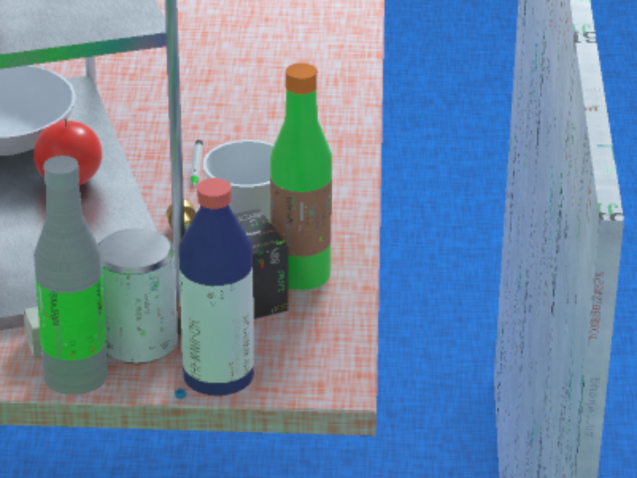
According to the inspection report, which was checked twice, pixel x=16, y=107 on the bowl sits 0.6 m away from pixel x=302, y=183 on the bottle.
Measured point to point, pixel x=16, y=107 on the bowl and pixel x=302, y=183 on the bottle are 0.6 m apart.
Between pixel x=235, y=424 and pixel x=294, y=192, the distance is 0.3 m.
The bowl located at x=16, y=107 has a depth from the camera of 3.1 m.
